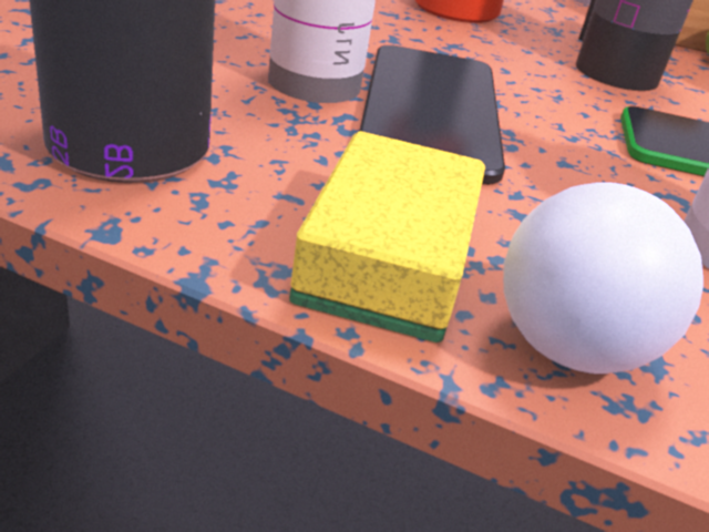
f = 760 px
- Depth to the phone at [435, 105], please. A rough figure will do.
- Maybe 17 inches.
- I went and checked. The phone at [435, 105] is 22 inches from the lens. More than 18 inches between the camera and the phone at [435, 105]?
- Yes.
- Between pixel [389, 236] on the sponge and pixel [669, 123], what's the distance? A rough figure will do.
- I get 14 inches.
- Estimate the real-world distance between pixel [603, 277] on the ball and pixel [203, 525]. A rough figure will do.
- I get 56 inches.
